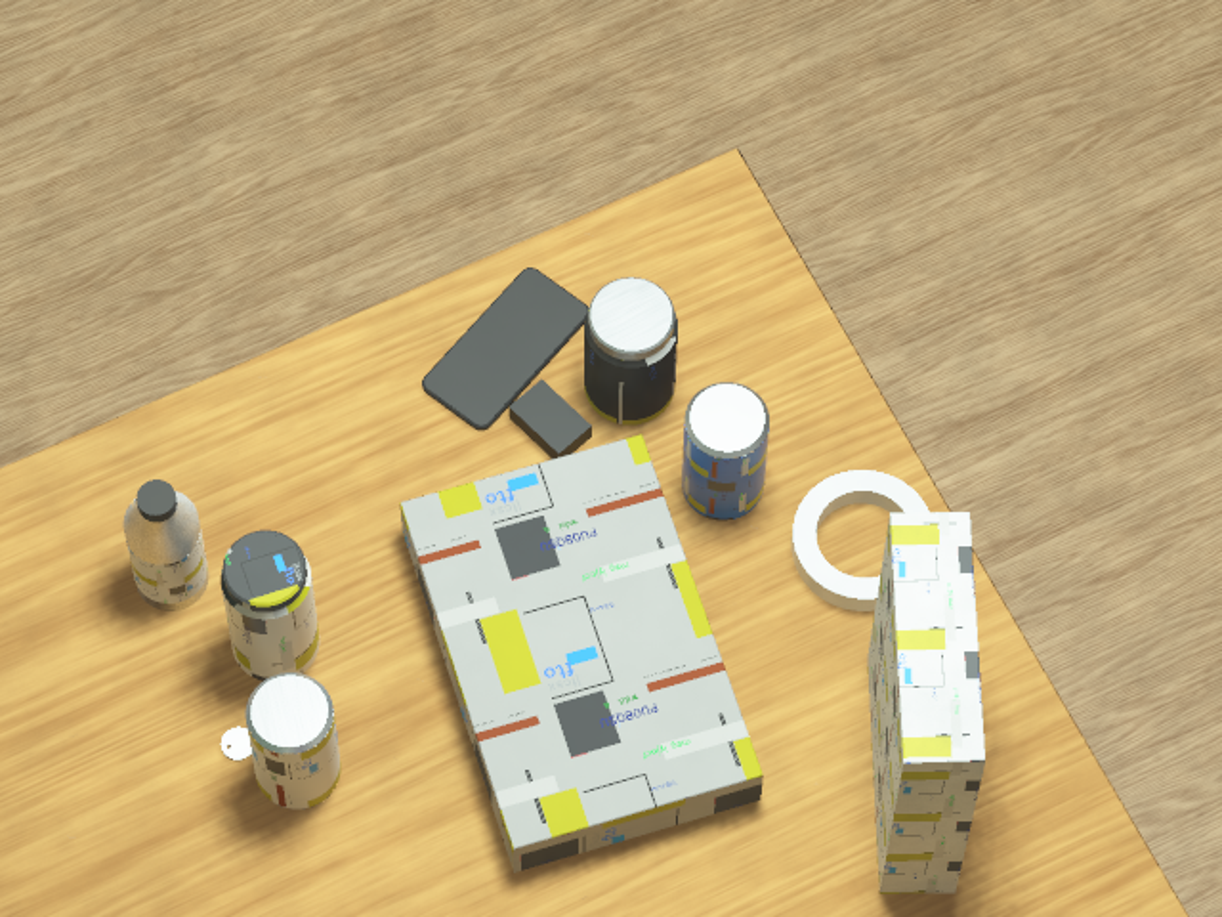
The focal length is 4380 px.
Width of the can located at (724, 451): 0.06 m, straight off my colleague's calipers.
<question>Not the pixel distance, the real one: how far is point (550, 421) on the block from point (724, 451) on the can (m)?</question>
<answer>I get 0.17 m.</answer>
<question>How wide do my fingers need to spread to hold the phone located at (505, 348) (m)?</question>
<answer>0.06 m</answer>
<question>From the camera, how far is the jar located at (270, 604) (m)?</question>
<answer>It's 3.1 m away.</answer>
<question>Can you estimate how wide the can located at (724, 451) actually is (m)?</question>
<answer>I'll go with the given 0.06 m.</answer>
